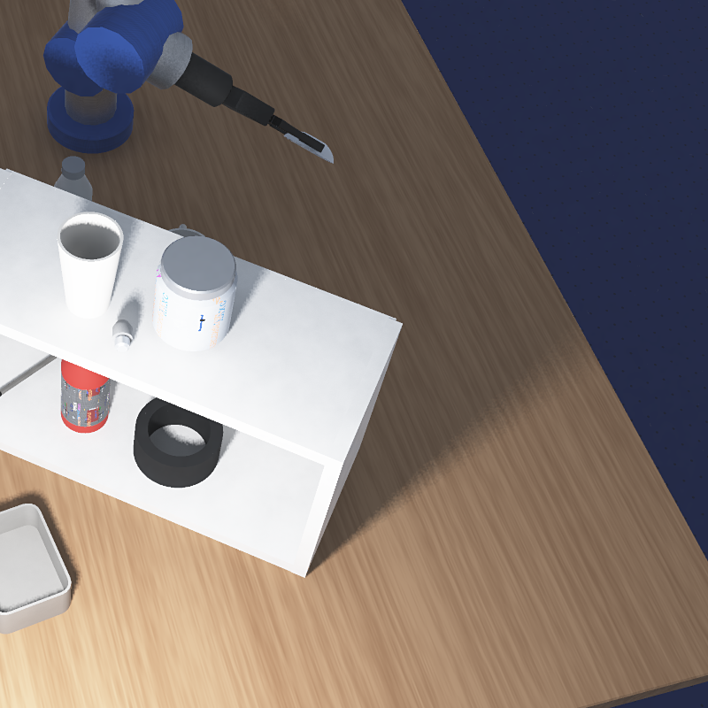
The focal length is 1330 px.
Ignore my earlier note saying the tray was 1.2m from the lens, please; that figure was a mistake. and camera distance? Depth: 1.54m.
